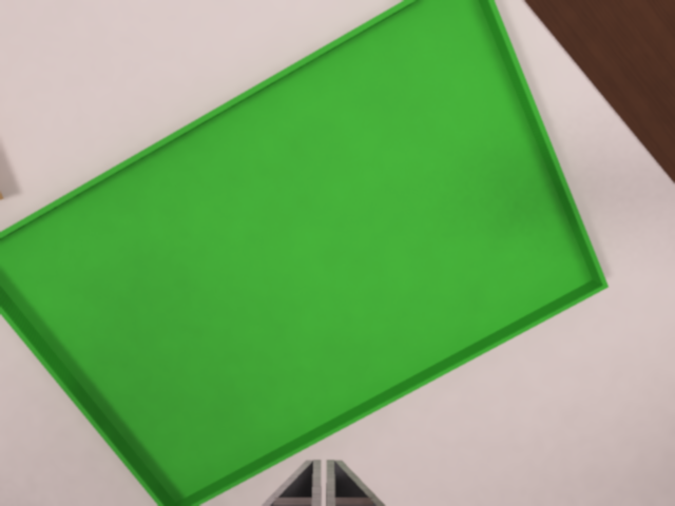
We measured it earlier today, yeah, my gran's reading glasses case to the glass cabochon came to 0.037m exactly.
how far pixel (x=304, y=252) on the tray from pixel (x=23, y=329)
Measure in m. 0.15m.
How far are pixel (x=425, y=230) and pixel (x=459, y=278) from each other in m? 0.03m.
